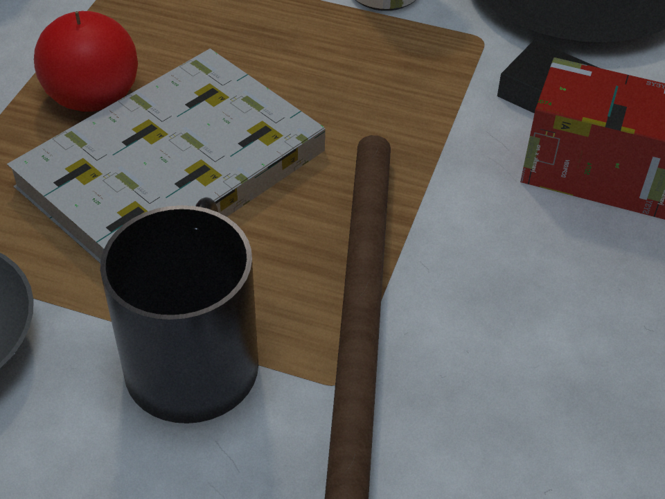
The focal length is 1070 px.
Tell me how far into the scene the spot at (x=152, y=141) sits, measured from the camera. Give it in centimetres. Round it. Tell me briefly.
79 centimetres.
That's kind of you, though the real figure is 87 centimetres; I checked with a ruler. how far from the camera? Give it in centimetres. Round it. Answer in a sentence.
The camera is 87 centimetres from the spot at (x=152, y=141).
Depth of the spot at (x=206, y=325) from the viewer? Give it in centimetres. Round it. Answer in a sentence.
It's 65 centimetres away.
